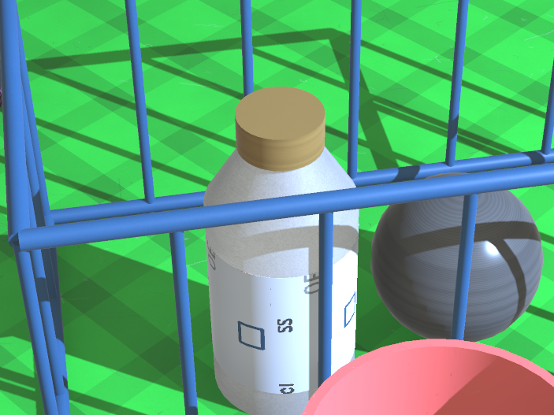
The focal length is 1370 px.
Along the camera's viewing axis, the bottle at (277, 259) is 46.2 cm out.
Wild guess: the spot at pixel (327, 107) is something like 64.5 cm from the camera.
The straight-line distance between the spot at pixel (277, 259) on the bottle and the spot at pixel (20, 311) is 14.7 cm.
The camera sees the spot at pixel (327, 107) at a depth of 66.7 cm.
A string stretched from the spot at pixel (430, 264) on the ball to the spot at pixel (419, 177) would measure 12.2 cm.
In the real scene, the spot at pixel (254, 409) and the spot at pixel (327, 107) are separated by 20 cm, point to point.
